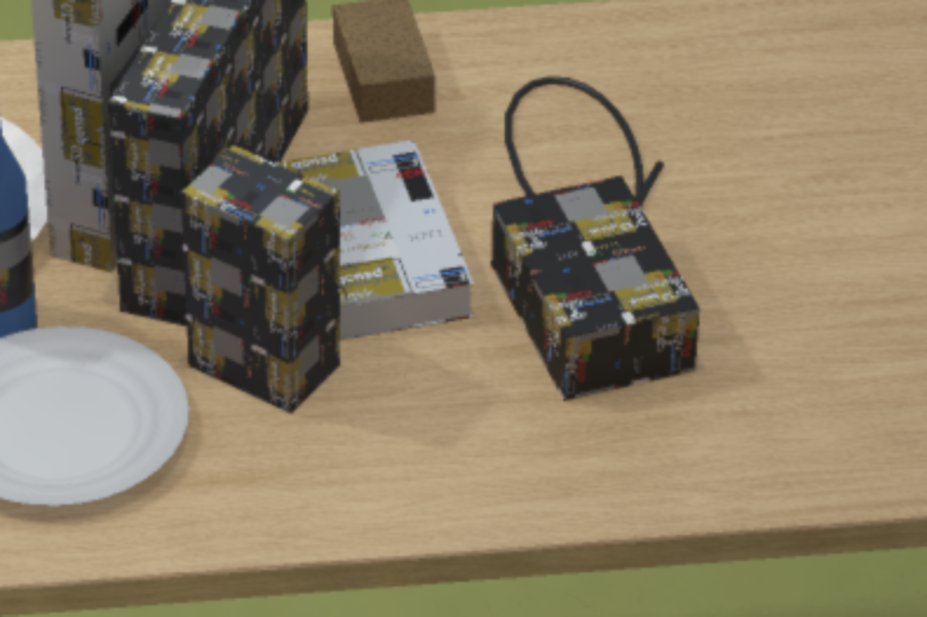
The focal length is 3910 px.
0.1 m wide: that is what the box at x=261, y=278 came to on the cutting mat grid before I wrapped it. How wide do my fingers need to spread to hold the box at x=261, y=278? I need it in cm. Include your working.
Real size = 10.0 cm (as stated)
No estimate is needed, so the answer is 10.0 cm.
